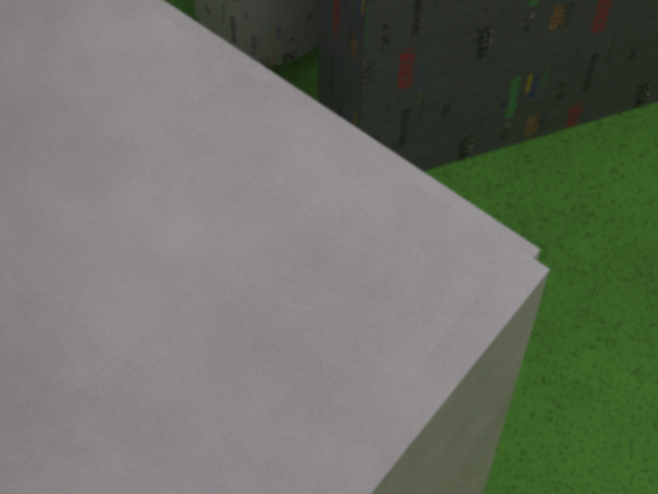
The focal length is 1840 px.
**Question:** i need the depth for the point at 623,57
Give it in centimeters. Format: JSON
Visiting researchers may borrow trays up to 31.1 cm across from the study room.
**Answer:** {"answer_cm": 82.1}

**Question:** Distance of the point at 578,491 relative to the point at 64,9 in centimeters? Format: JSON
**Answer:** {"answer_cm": 37.1}

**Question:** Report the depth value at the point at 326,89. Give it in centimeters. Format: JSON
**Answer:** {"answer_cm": 84.4}

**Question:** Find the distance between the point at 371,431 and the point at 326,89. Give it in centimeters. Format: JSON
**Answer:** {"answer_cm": 40.9}

